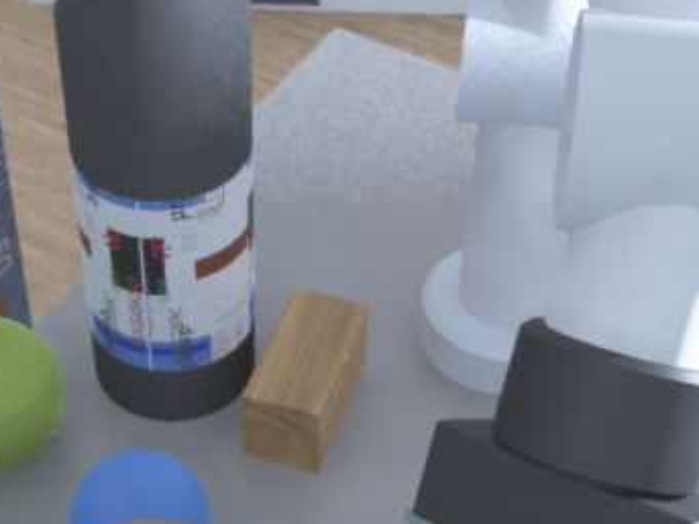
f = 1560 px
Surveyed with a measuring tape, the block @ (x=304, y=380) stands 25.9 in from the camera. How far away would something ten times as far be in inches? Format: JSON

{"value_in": 259}

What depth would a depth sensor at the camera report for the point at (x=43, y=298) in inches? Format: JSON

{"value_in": 66.8}

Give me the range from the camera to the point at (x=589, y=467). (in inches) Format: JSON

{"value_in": 15.5}

